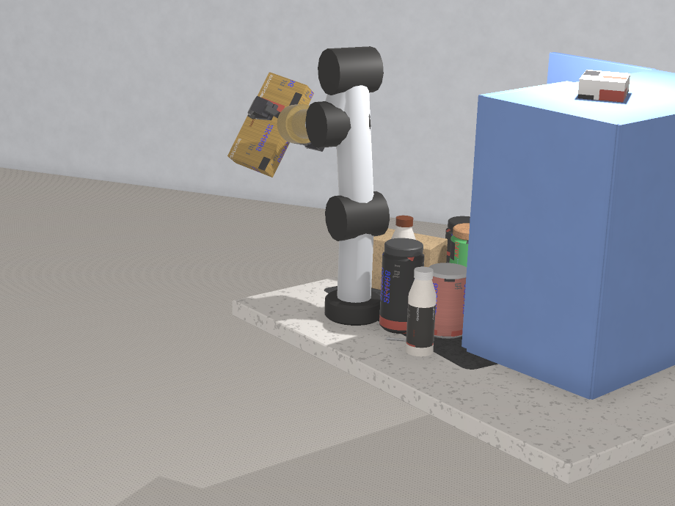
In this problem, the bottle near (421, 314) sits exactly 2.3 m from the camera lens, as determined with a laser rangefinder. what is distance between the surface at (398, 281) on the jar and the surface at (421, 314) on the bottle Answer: 0.1 m
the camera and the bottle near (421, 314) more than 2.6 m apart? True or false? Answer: false
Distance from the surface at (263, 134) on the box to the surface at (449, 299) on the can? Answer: 0.6 m
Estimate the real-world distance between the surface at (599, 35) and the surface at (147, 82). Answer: 2 m
